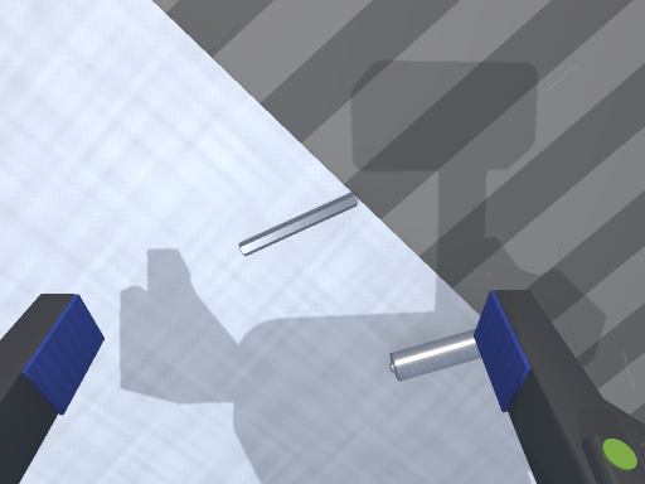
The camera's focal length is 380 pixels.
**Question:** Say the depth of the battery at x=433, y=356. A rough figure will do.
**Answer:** Around 14 centimeters.

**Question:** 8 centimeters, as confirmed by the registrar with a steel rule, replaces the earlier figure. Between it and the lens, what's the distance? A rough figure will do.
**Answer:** The stated value is 8 centimeters.

